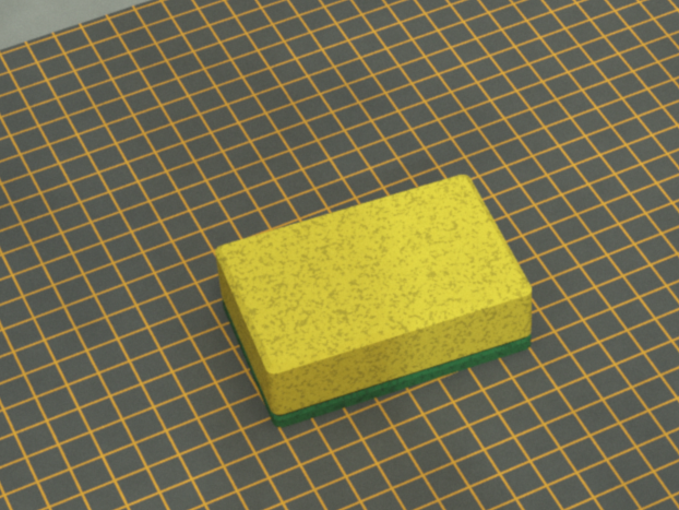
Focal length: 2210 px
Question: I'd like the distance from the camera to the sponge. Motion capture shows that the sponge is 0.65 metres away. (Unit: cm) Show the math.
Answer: Distance = 65.0 cm (from the question)
There's nothing to calculate: the depth is 65.0 cm.
